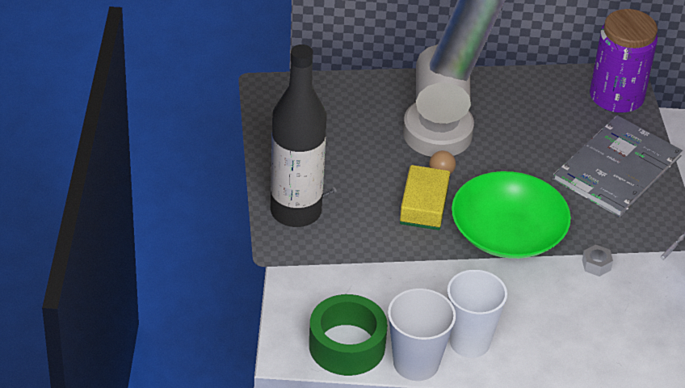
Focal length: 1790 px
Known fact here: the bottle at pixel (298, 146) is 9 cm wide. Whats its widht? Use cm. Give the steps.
Real size ≈ 9.0 cm (as stated)
No estimate is needed, so the answer is 9.0 cm.
